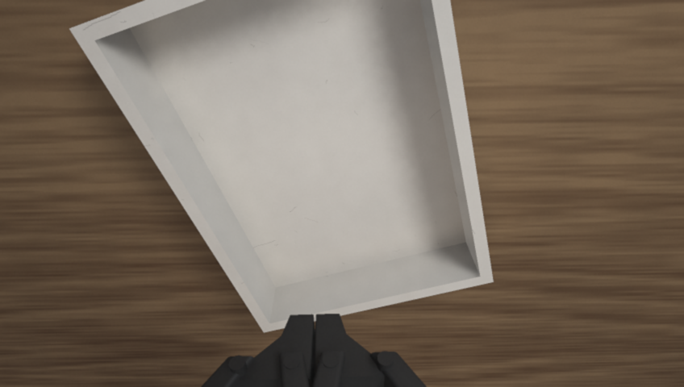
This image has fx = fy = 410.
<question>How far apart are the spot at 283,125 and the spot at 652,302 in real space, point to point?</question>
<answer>approx. 30.7 cm</answer>
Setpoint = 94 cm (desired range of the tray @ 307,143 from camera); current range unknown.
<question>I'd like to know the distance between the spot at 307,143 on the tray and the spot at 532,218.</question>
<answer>approx. 15.5 cm</answer>
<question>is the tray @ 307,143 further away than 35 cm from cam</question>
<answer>no</answer>
